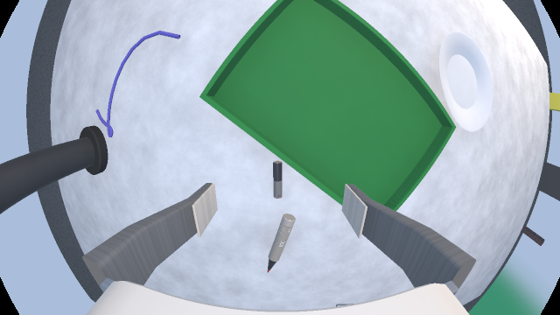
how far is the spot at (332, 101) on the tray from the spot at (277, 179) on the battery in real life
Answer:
Around 11 cm.
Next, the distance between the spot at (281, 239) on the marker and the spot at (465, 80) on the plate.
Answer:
Close to 37 cm.
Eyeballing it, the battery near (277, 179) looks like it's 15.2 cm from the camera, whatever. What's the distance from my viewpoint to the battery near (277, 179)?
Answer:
Close to 21.7 cm.
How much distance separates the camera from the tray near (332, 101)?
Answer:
About 20.1 cm from the camera.
